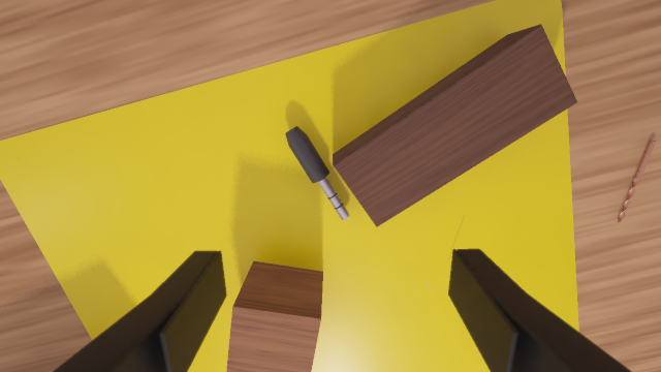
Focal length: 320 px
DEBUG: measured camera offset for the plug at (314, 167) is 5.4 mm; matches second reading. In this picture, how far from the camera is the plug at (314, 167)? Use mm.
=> It looks closer to 183 mm, so I'd double-check that 5.4 mm.
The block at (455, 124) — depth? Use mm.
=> approx. 158 mm
